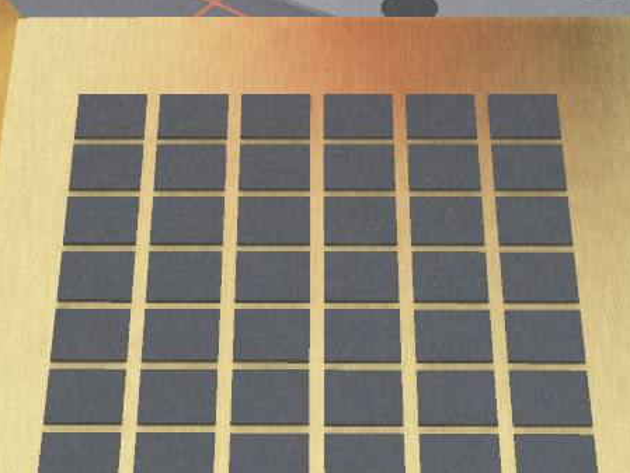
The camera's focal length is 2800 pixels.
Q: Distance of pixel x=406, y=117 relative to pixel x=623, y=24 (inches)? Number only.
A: 2.6
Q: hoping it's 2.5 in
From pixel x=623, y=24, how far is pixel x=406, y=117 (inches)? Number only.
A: 2.6
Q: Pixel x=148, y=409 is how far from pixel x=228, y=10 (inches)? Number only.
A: 6.4
